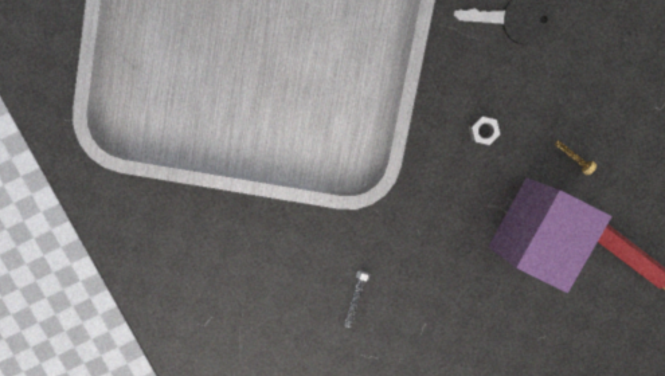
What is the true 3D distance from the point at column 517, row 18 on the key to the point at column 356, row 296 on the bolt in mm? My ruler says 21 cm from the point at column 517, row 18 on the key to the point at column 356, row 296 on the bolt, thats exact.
Straight line: 210 millimeters.
